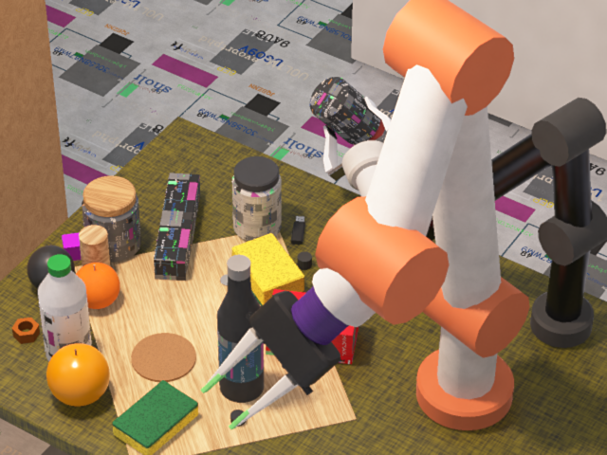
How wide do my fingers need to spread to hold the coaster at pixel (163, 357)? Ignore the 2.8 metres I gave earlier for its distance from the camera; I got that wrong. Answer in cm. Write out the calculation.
Depth ~ 264.4 cm
Endpoints: (131, 357), (195, 357)
Span in pixels = 195 - 131 = 64 px
Focal length ~ 1950 px
True span = depth * span in pixels / focal length = 264.4 * 64 / 1950 = 8.7 cm
